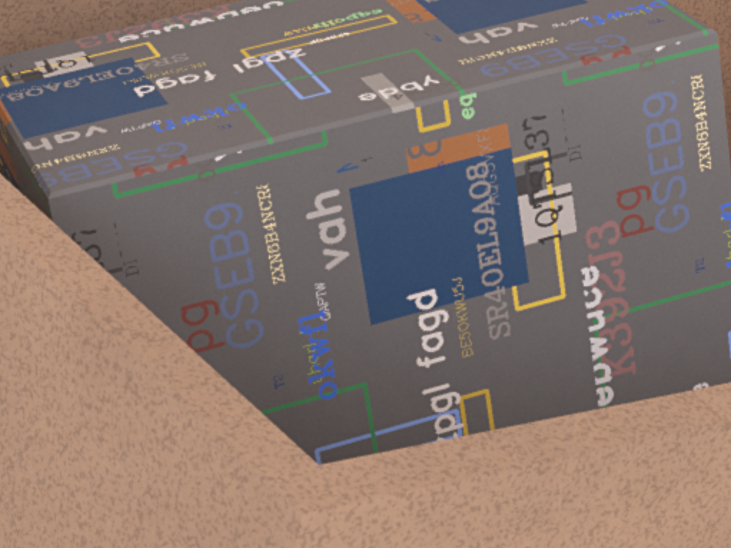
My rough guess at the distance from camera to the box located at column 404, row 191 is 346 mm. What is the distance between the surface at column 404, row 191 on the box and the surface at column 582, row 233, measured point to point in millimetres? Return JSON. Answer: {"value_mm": 36}
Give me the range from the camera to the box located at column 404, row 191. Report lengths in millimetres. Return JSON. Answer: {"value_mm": 451}
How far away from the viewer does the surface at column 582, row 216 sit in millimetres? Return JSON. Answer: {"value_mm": 464}
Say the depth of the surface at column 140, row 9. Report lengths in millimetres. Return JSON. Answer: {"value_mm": 543}
